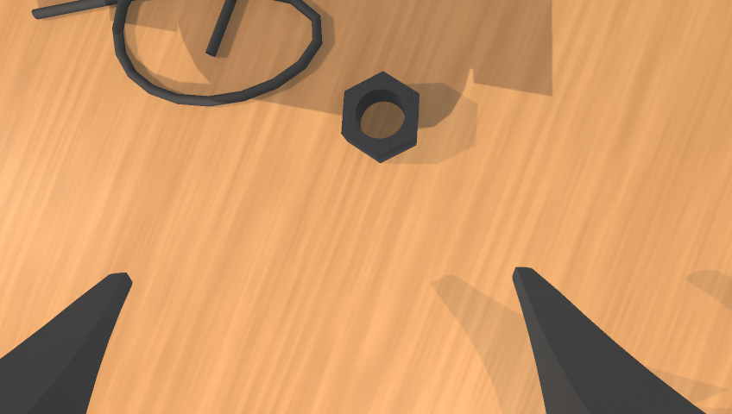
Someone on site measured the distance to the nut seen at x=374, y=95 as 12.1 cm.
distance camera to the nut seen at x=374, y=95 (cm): 12.1
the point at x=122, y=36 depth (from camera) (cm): 13.8
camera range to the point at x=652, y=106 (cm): 11.8
